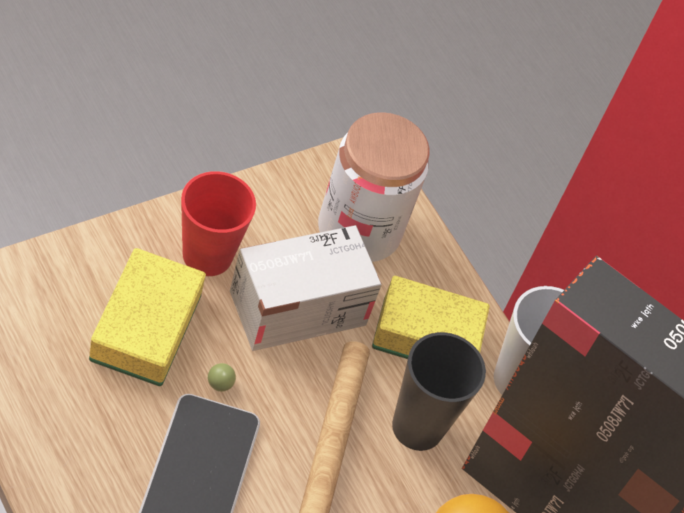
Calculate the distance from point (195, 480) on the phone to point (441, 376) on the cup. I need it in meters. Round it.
From point (195, 480) on the phone to point (441, 376) on the cup it is 0.2 metres.

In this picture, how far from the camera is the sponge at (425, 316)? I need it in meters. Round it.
The sponge at (425, 316) sits 1.4 metres from the camera.

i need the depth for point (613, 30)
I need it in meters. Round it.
The camera sees point (613, 30) at a depth of 3 metres.

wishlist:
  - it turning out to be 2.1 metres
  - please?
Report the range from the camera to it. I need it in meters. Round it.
Point (613, 30) sits 3 metres from the camera.

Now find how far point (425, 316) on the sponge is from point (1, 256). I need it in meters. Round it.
Point (425, 316) on the sponge and point (1, 256) are 0.4 metres apart.

